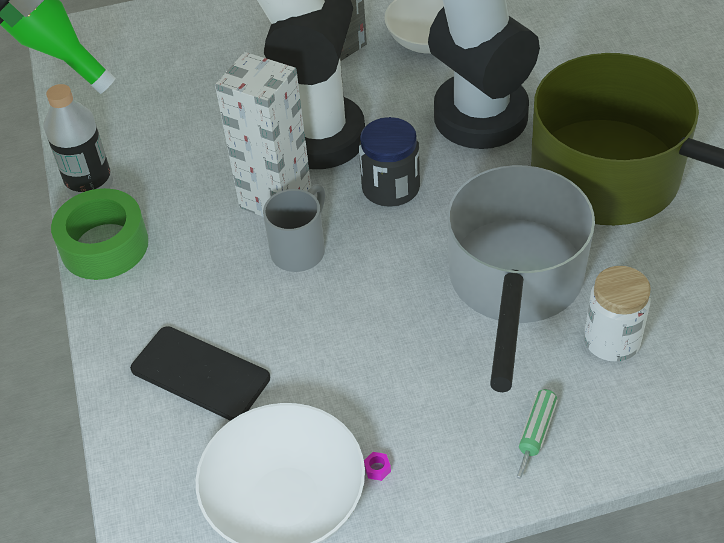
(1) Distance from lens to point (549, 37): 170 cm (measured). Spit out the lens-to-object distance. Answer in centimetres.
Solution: 170 cm
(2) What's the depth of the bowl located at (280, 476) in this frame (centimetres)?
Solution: 123.6 cm
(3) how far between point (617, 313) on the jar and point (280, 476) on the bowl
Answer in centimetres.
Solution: 41.4 cm
